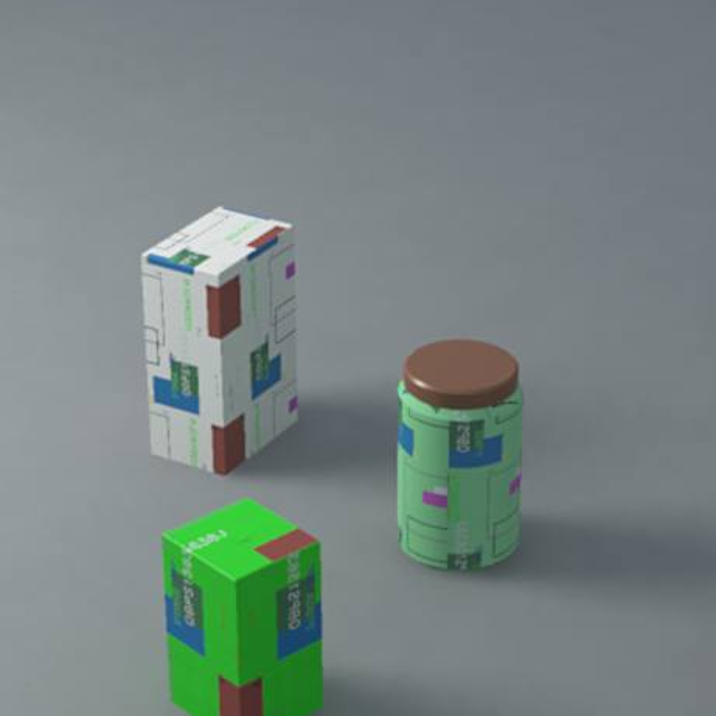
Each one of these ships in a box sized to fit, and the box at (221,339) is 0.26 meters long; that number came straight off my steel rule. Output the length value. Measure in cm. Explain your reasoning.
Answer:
Real span ≈ 26.0 cm (your figure)
So the length is 26.0 cm.
